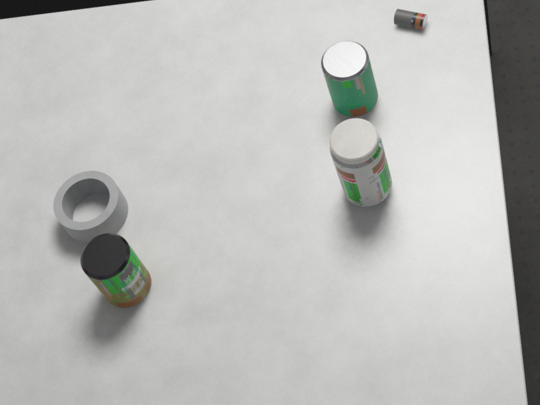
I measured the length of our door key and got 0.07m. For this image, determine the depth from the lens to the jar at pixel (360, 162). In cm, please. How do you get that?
Actual size ≈ 7.4 cm
Edge pixels: (336, 170), (385, 154)
Apparent size = sqrt((385 - 336)^2 + (170 - 154)^2) = 52 px
Focal length ≈ 1200 px
Distance from the camera = focal length * actual size / apparent size = 1200 * 7.4 / 52 = 170.8 cm
